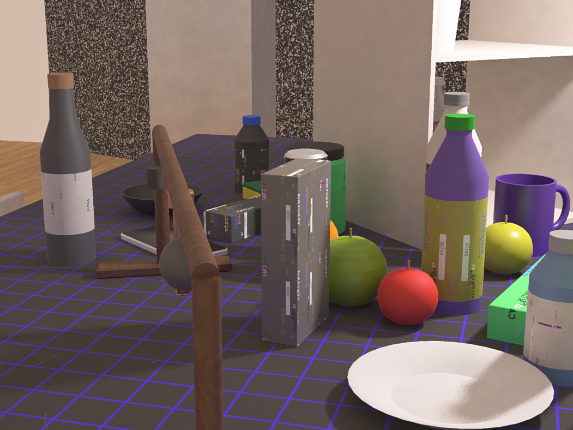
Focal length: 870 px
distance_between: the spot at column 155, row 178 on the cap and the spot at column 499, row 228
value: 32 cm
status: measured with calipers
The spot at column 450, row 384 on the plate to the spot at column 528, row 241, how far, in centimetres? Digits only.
26.6
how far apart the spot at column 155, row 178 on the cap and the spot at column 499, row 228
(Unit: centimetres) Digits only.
32
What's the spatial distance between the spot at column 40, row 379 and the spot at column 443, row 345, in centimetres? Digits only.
28.4
